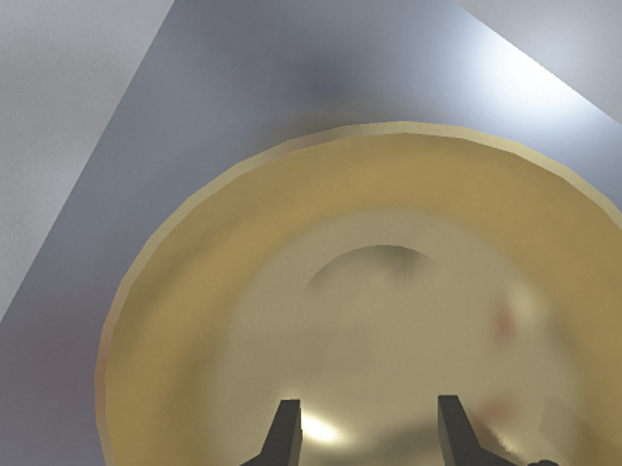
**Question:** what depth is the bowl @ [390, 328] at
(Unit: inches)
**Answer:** 8 inches

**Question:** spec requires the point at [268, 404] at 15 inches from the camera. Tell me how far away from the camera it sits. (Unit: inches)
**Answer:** 8.2 inches

